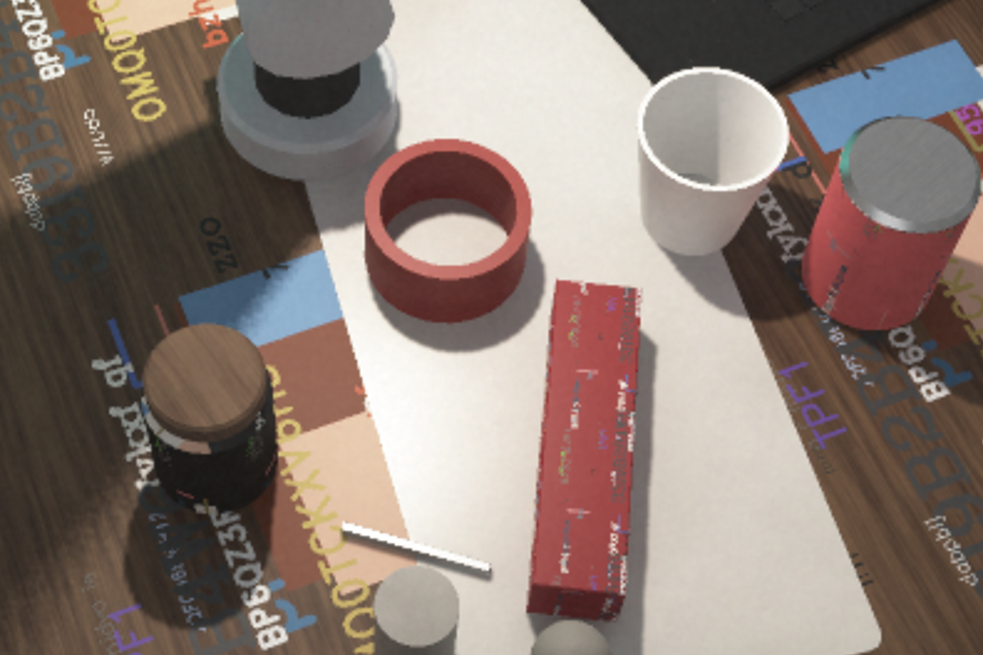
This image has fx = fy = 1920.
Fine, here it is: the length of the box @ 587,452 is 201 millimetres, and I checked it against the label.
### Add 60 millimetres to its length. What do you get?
261 millimetres.

